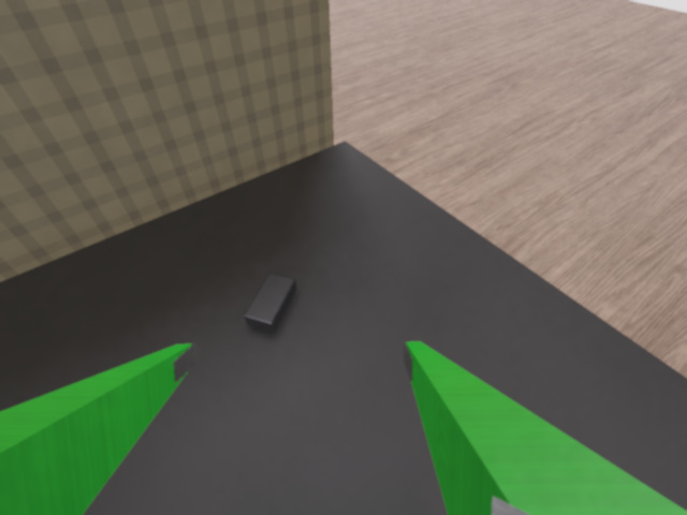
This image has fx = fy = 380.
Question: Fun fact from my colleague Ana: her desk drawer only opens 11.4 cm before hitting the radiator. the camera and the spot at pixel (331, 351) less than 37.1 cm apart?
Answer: yes

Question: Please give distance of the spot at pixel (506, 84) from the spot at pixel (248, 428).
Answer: About 256.8 cm.

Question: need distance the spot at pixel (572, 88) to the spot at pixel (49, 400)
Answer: Roughly 278.2 cm in a straight line.

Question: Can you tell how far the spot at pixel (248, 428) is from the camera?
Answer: 26 cm from the camera.

